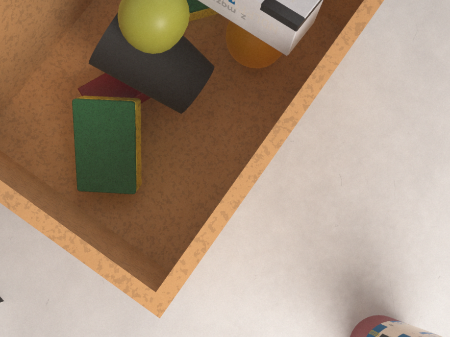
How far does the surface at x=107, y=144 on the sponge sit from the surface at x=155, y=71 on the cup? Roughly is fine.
0.1 metres
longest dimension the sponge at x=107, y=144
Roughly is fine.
0.1 metres
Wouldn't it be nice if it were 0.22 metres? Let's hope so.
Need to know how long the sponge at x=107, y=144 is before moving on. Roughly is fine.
0.1 metres
